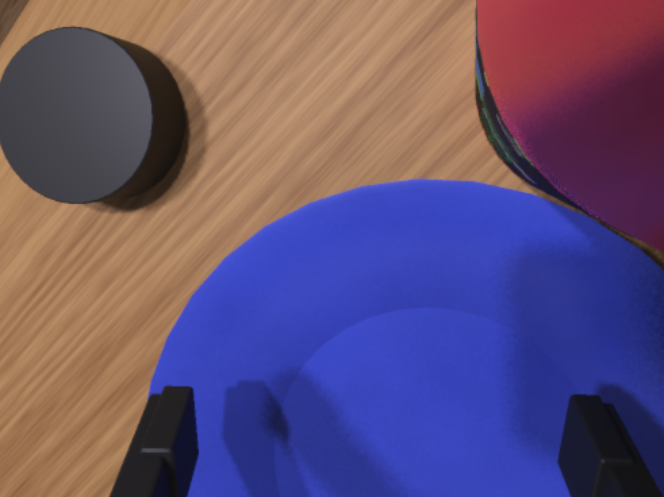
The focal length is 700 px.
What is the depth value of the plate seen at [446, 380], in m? 0.19 meters.
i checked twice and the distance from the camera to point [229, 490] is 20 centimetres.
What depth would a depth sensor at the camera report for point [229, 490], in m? 0.2 meters.
